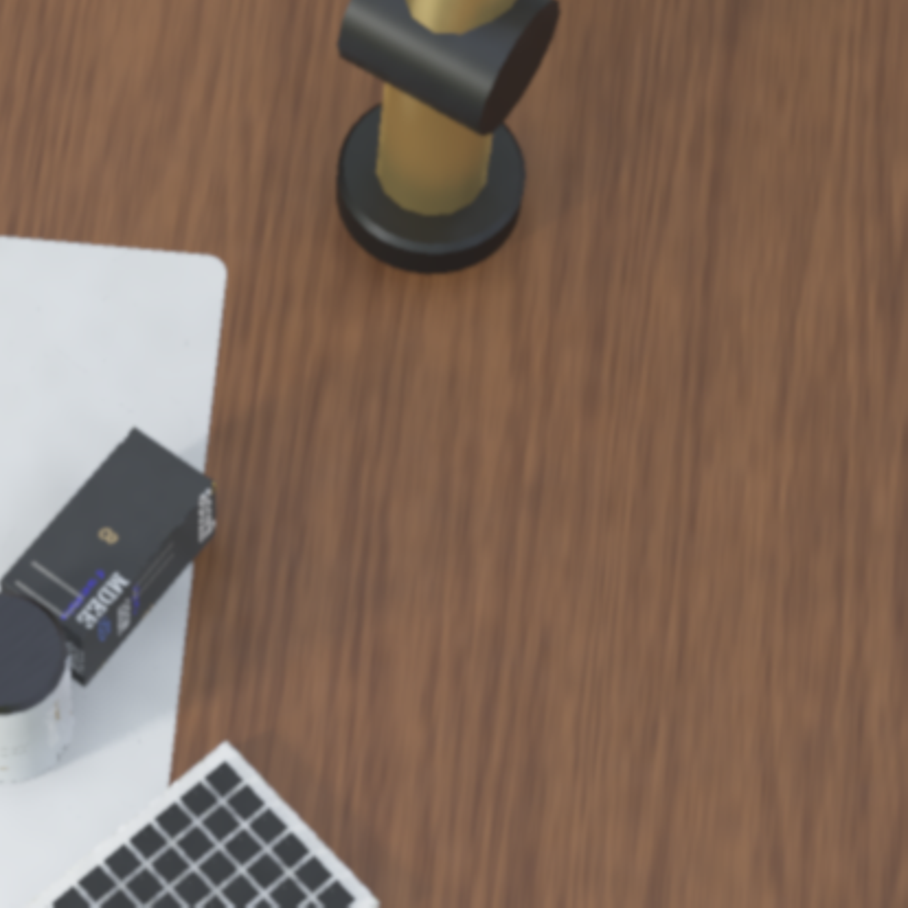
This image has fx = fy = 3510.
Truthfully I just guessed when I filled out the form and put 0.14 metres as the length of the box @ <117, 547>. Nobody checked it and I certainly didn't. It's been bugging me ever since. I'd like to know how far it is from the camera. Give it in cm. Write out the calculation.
Actual span ≈ 12.2 cm
Edges: (55, 618), (188, 463)
Span in the image = √((188 − 55)² + (618 − 463)²) = 204 px
Distance from the camera = focal length × actual span / span in the image = 3510 × 12.2 / 204 = 209.9 cm
